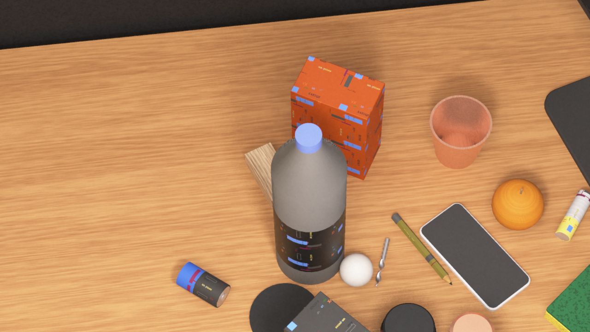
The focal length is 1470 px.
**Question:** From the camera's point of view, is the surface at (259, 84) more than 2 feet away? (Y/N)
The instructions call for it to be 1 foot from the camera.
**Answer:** Y

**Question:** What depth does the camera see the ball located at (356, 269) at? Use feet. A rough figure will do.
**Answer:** 6

